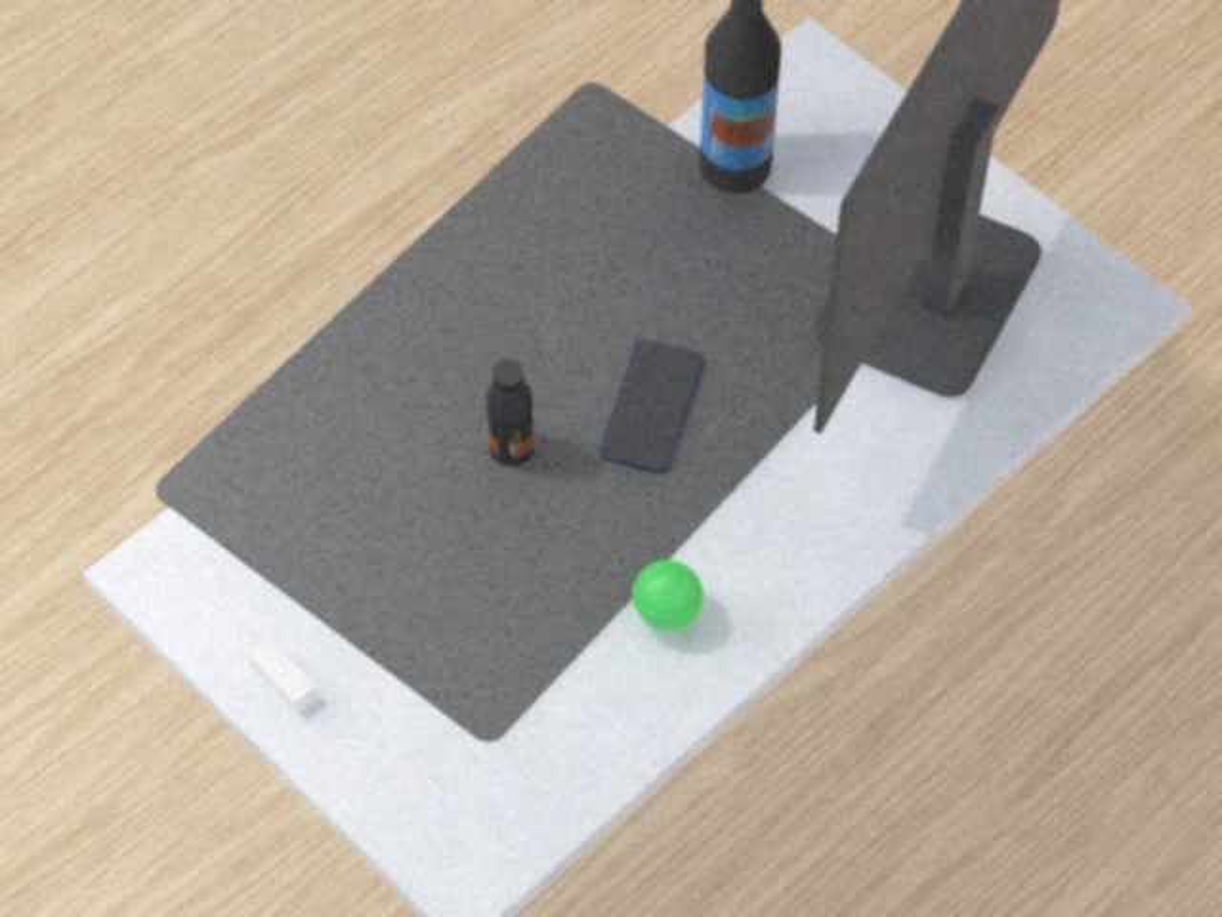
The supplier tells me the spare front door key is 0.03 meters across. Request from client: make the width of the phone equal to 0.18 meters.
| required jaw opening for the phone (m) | 0.07 |
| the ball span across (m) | 0.06 |
